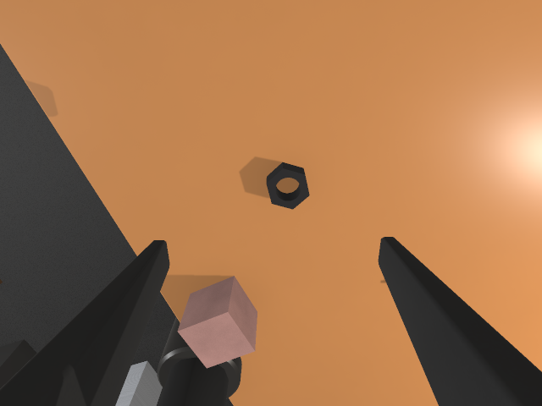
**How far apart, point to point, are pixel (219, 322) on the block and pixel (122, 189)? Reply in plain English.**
I get 143 millimeters.

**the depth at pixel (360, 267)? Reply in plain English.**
328 millimeters, roughly.

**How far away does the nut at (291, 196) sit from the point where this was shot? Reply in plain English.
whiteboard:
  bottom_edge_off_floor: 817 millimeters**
Somewhere near 288 millimeters.

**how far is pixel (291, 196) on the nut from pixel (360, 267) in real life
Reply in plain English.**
About 104 millimeters.

